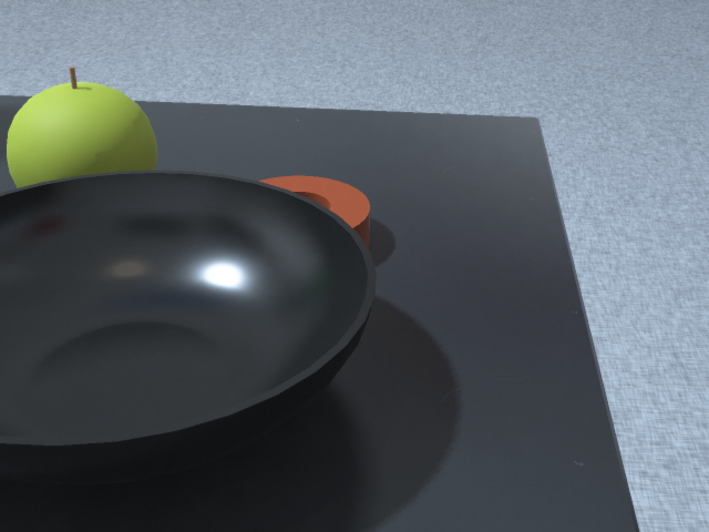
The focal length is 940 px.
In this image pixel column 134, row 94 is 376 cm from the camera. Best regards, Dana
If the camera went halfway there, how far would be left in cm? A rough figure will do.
188 cm
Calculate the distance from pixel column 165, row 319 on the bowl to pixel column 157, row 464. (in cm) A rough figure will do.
15 cm
